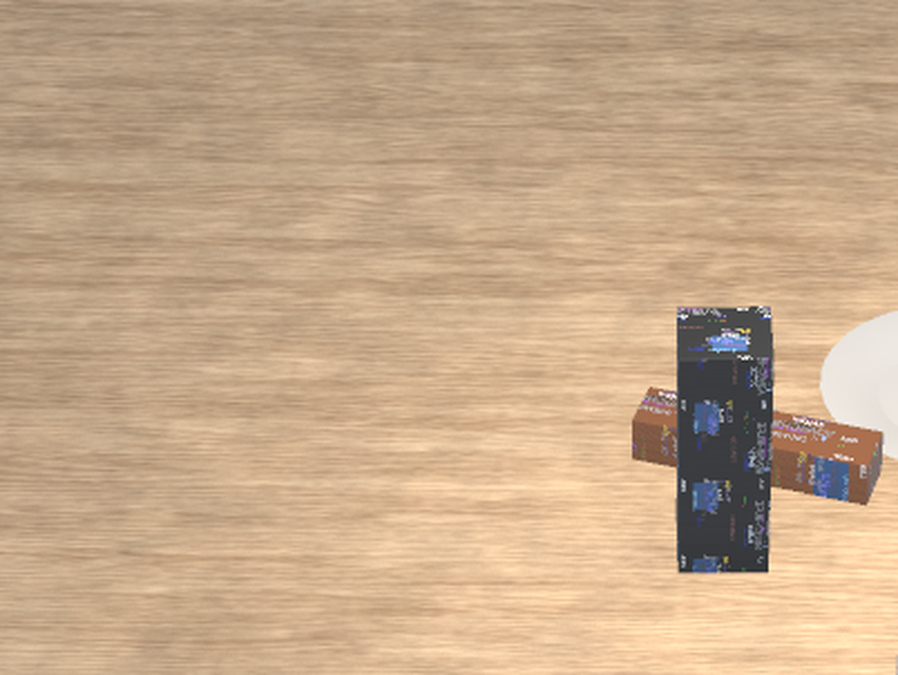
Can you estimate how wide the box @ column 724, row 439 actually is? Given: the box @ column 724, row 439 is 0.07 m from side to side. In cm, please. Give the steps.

Actual size ≈ 7.0 cm (your figure)
So the width is 7.0 cm.
